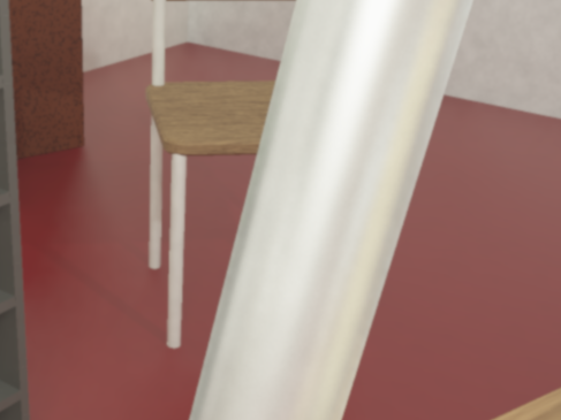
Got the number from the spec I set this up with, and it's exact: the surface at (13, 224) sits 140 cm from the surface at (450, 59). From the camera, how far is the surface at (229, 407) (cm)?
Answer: 37.3
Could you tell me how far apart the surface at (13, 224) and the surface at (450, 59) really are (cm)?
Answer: 140
